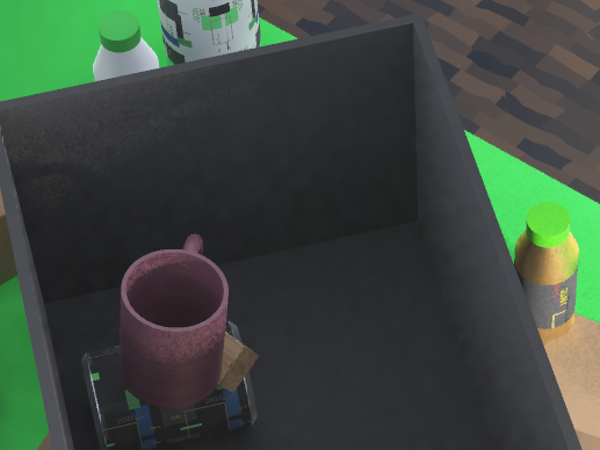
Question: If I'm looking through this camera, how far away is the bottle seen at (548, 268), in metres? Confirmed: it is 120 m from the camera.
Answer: That 120 m doesn't fit this picture. I'd estimate 1.58 m.

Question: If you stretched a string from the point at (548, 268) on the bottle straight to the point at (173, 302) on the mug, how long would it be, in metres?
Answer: 0.27 m

